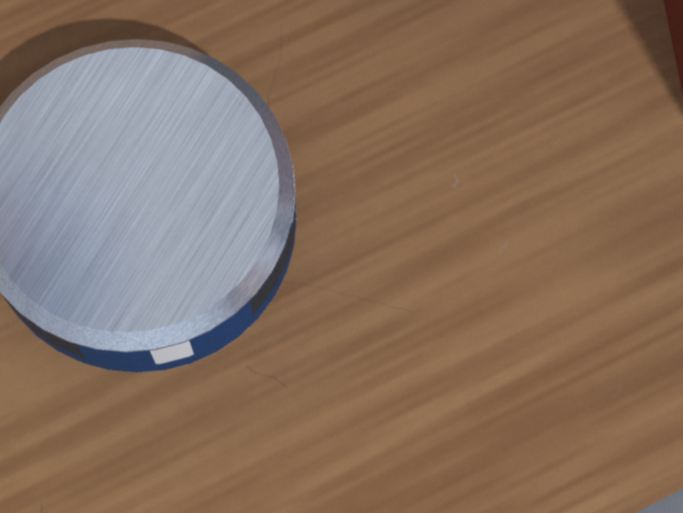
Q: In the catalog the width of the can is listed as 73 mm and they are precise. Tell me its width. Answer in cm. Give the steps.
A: Actual size = 7.3 cm (given)
Answer: 7.3 cm
